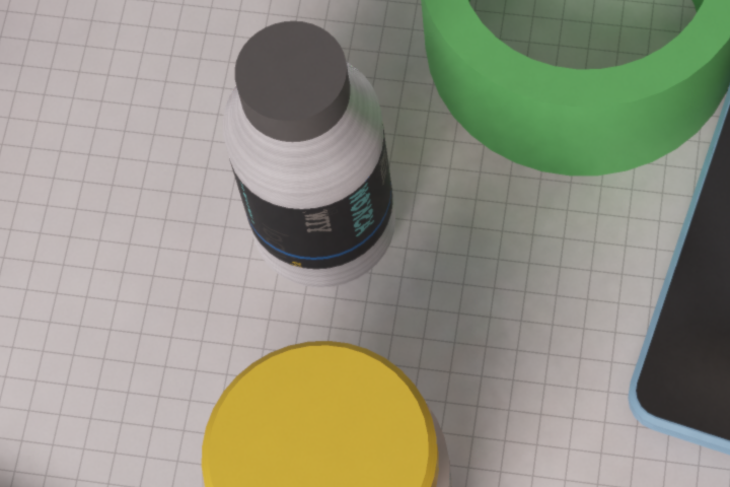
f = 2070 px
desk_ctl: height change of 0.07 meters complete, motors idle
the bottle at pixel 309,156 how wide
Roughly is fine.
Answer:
approximately 0.04 meters
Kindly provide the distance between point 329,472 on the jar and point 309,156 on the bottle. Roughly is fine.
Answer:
approximately 0.1 meters
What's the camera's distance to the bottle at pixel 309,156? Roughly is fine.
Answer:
approximately 0.56 meters
